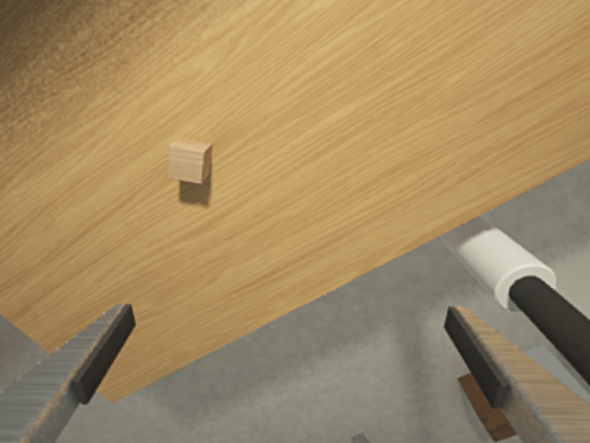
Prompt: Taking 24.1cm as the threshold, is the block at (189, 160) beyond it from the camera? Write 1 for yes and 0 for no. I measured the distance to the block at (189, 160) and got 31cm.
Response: 1

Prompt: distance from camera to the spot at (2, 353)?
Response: ~145.7cm

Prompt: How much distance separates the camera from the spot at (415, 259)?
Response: ~126cm

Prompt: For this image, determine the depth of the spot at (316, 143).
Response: ~33.9cm

